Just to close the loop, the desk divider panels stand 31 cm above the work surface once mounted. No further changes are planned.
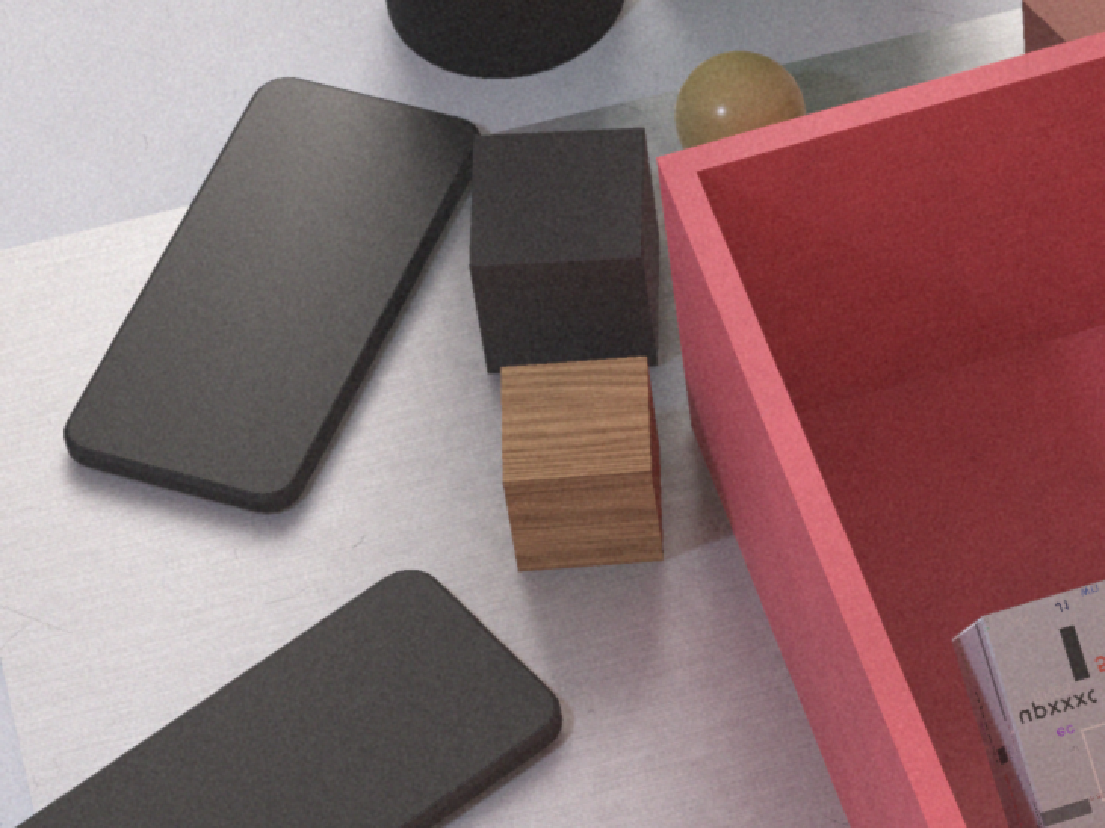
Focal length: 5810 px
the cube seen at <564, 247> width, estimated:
6 cm
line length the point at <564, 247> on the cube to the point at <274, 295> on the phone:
10 cm
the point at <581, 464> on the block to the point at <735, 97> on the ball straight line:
15 cm
